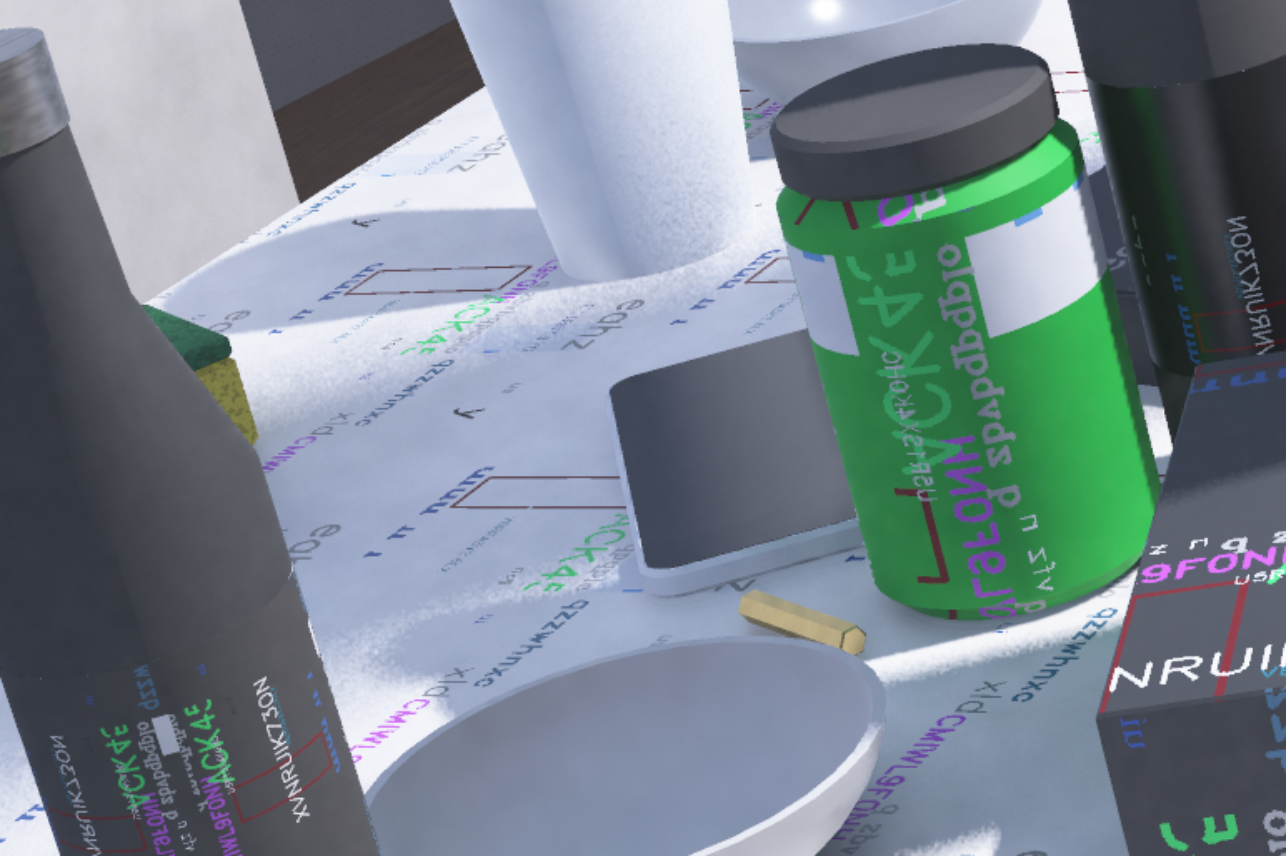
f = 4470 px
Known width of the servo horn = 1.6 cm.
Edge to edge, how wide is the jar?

7.3 cm

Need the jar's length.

13.7 cm

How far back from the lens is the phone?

118.3 cm

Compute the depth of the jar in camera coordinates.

104 cm

